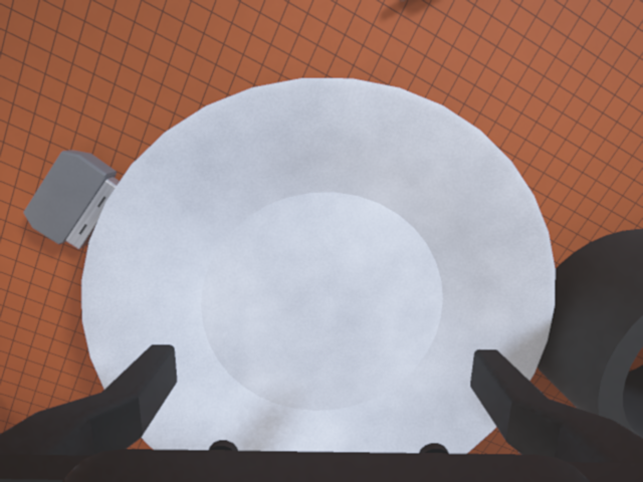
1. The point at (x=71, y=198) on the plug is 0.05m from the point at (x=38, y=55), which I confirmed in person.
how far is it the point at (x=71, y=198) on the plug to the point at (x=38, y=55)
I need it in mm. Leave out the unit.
50
